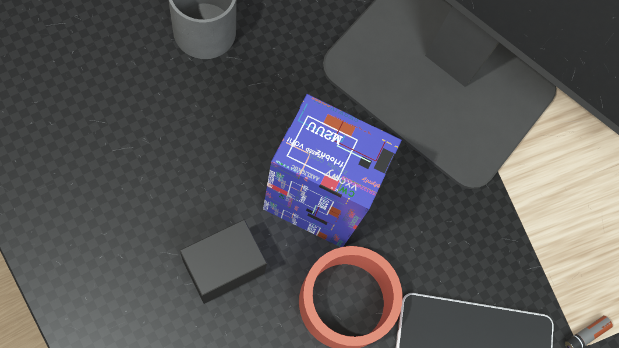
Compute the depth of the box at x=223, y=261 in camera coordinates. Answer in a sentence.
I'd say 699 mm.
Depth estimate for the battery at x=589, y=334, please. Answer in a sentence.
Its depth is about 757 mm.
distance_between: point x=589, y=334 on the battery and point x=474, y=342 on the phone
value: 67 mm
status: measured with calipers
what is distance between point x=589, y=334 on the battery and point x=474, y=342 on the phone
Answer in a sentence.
The stated value is 67 mm.
